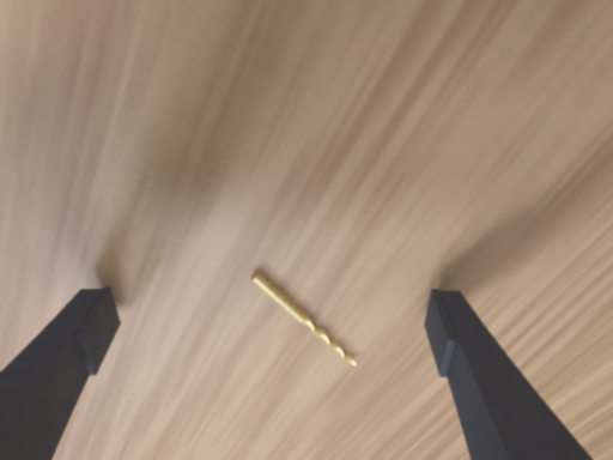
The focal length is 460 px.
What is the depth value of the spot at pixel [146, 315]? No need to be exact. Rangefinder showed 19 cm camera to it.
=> The camera is 19 cm from the spot at pixel [146, 315].
